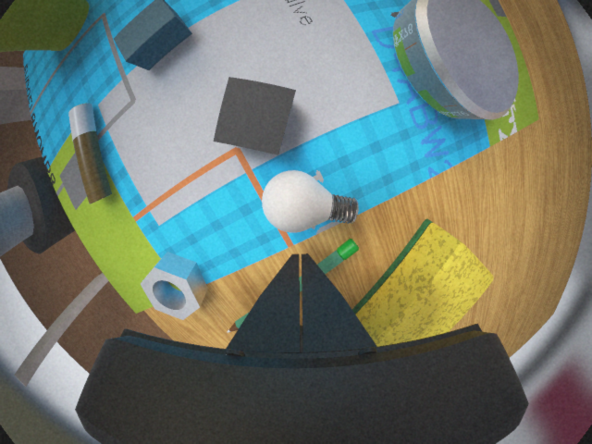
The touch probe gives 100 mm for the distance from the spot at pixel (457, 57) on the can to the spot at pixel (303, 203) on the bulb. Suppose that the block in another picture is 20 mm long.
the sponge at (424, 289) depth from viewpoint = 102 mm
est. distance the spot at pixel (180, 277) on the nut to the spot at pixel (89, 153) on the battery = 93 mm
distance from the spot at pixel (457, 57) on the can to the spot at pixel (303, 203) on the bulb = 100 mm
